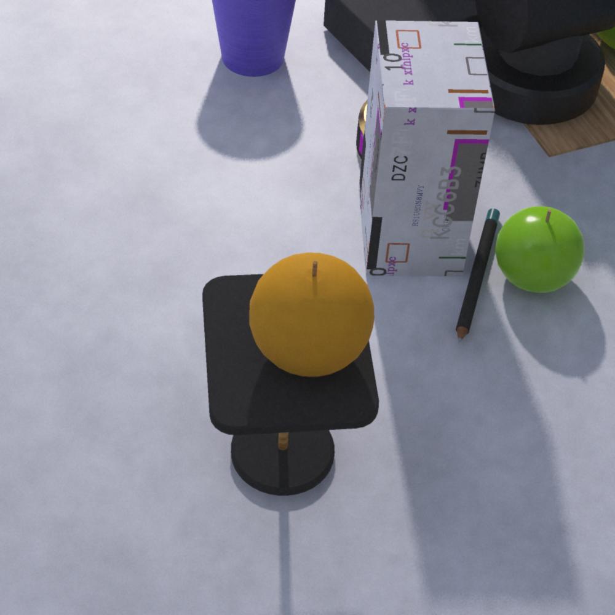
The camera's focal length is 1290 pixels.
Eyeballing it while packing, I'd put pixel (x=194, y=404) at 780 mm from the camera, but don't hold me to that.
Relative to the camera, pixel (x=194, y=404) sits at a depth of 860 mm.
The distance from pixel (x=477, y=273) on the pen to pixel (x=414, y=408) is 127 mm.
